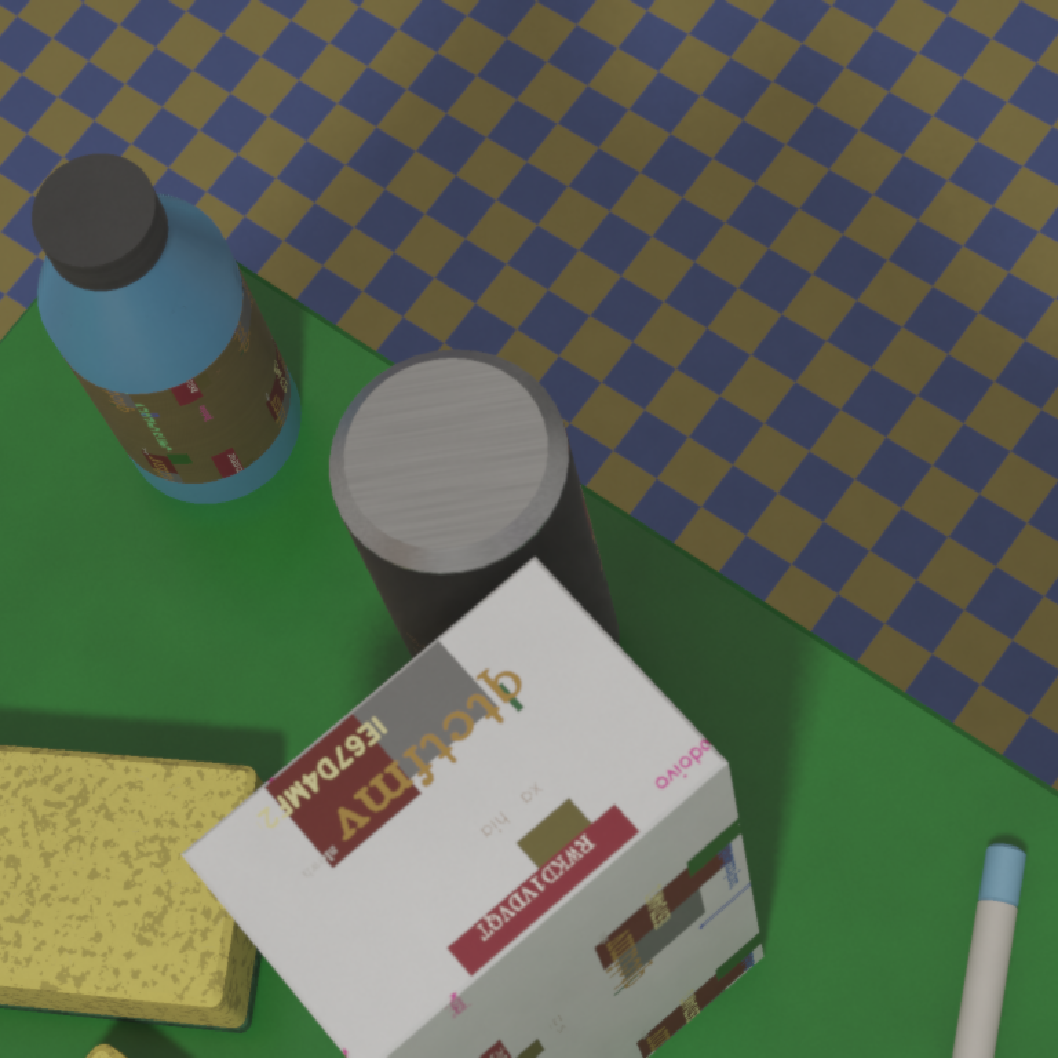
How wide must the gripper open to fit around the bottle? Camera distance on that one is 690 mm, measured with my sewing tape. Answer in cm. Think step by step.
Depth ≈ 69.0 cm, as given
Edges: (73, 370), (245, 283)
Size in the image = √((245 − 73)² + (370 − 283)²) = 193 px
Focal length ≈ 2720 px
Physical size = depth × size in the image / focal length = 69.0 × 193 / 2720 = 4.9 cm
